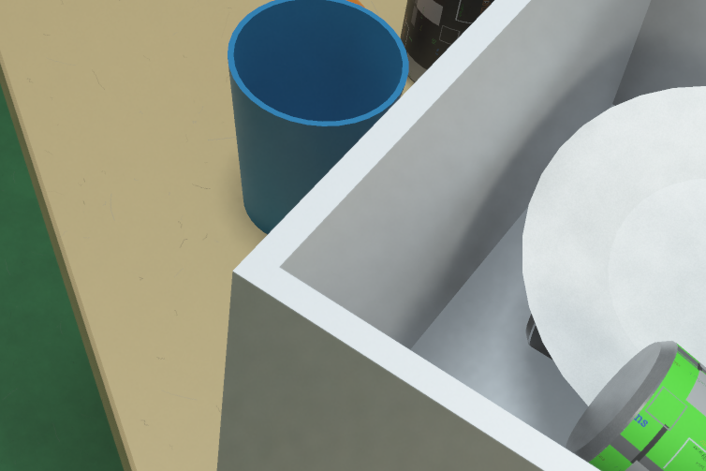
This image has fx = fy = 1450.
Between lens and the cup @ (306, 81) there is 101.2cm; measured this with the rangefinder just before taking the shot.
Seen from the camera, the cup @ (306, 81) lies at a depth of 101.2cm.
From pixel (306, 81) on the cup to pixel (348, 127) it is 12.1cm.
